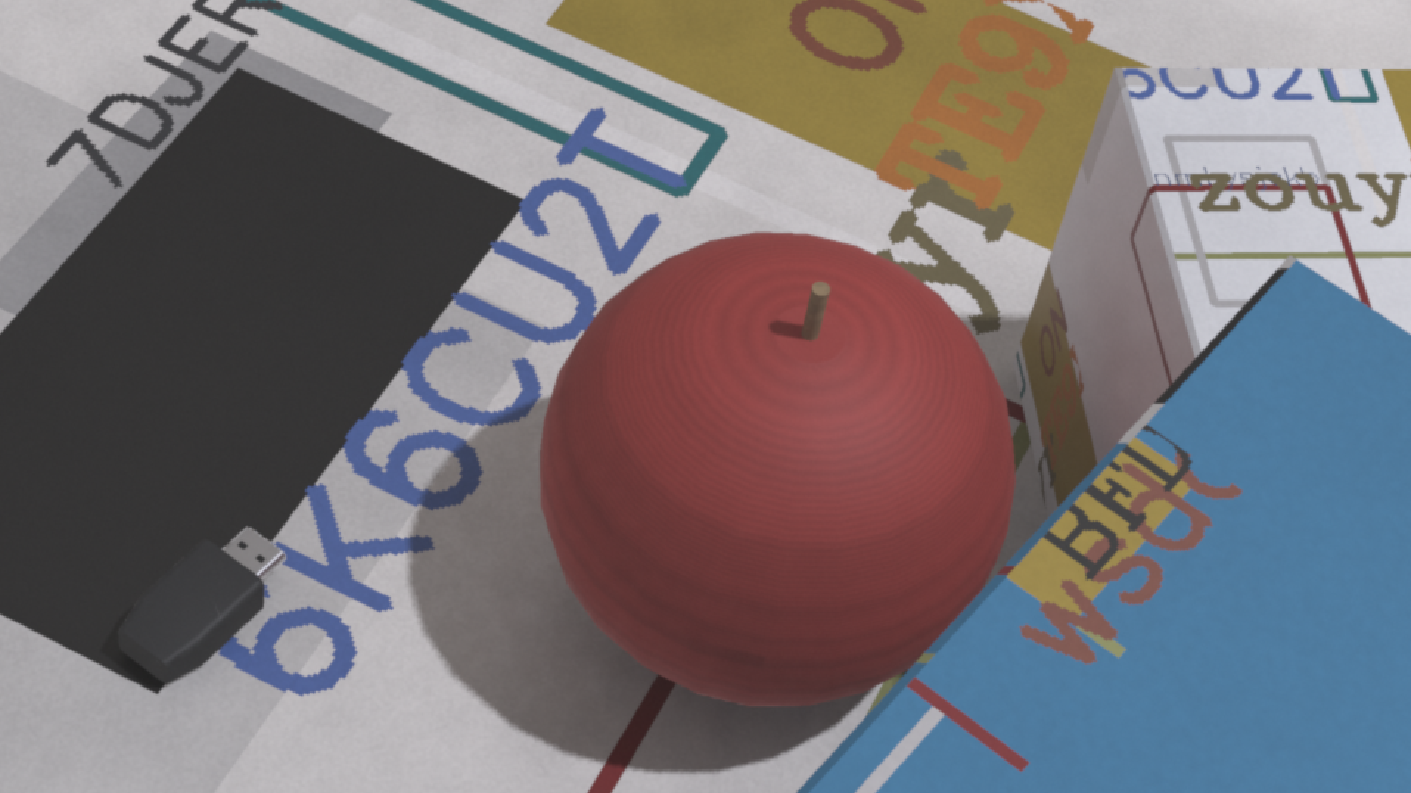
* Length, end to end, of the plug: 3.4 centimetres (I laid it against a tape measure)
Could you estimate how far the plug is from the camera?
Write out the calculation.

True span = 3.4 cm (your figure)
Edges: (138, 662), (267, 539)
Span in pixels = √((267 - 138)² + (662 - 539)²) = 178 px
Focal length ≈ 2710 px
Depth = focal length · true span / span in pixels = 2710 · 3.4 / 178 = 51.8 cm
